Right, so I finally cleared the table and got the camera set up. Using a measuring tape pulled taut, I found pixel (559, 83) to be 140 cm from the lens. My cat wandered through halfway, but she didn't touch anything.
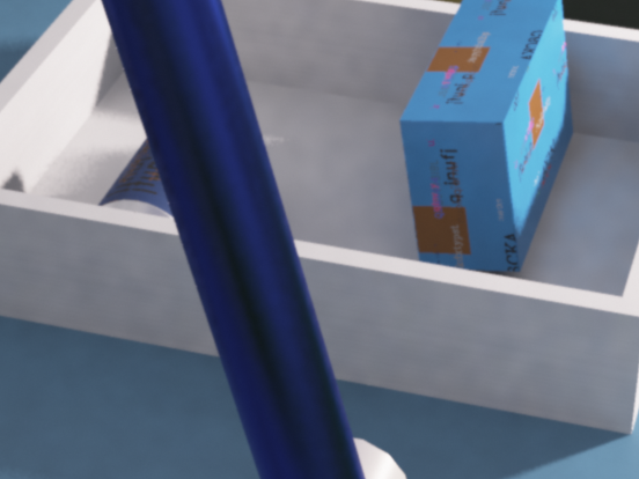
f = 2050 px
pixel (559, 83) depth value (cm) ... 140
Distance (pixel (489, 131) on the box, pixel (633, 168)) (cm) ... 21
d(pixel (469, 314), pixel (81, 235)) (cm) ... 24
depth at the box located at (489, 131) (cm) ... 125
